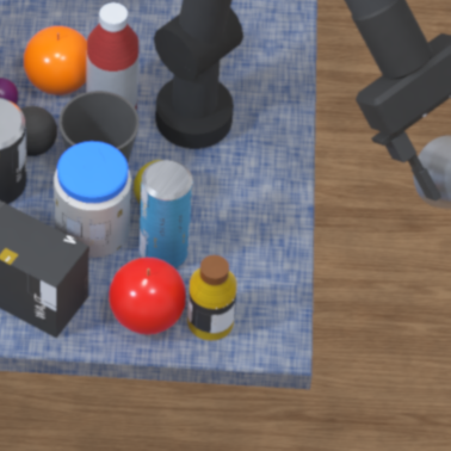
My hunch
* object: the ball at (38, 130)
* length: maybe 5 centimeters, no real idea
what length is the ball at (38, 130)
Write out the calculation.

Distance ≈ 269.1 cm
Edge pixels: (37, 106), (43, 153)
Size in the image = √((43 - 37)² + (153 - 106)²) = 47 px
Focal length ≈ 2420 px
Physical size = distance · size in the image / focal length = 269.1 · 47 / 2420 = 5.2 cm
